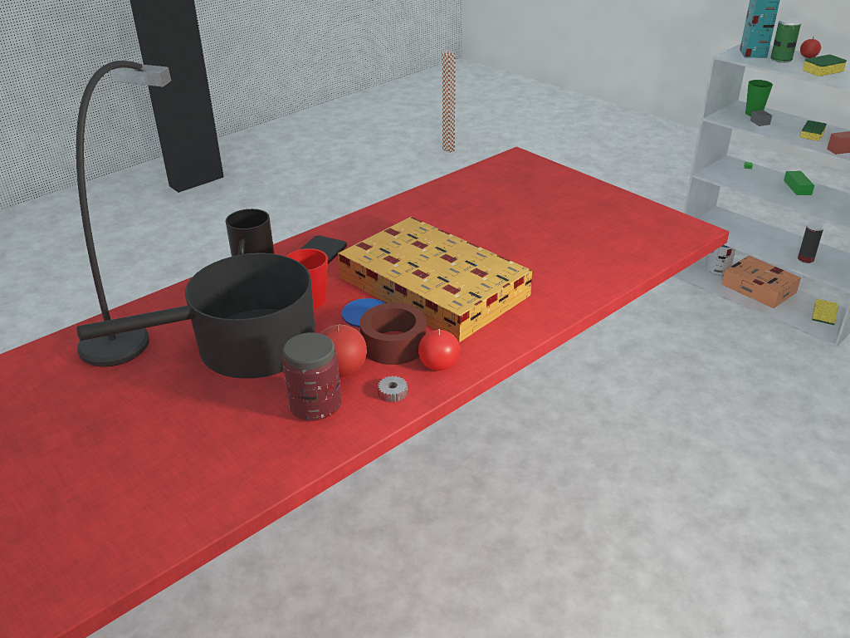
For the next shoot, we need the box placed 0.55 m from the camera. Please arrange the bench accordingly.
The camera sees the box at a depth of 1.45 m.
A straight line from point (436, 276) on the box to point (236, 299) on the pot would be 0.35 m long.
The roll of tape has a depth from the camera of 1.4 m.
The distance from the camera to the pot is 1.44 m.
